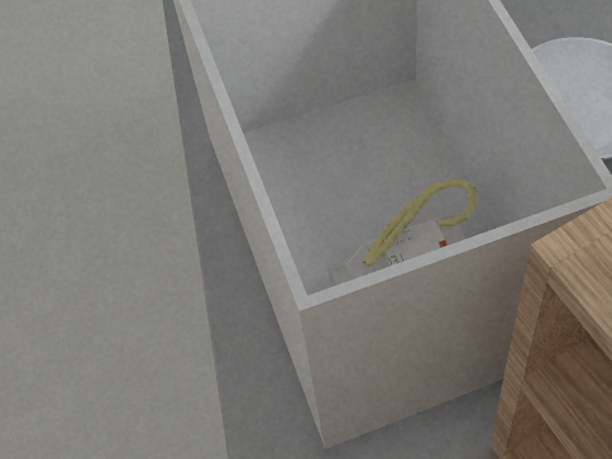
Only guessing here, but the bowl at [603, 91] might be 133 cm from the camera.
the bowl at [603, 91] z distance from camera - 88 cm
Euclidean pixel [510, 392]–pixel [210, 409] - 88 cm
